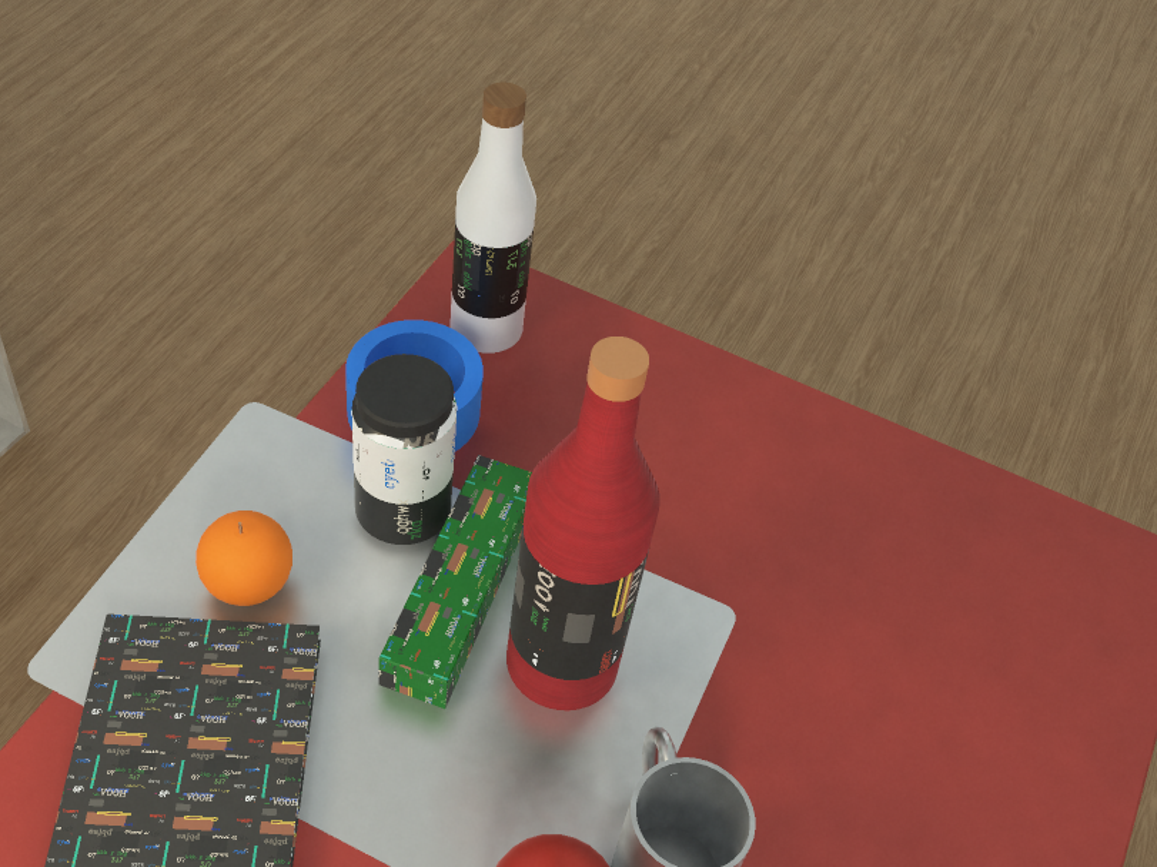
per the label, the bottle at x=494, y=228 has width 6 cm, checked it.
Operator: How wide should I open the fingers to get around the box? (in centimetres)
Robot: Approx. 5 cm.
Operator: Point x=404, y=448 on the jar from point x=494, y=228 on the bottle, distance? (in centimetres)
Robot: Approx. 21 cm.
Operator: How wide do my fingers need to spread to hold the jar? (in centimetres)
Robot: Approx. 7 cm.
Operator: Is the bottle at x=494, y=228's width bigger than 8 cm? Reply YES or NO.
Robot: NO.
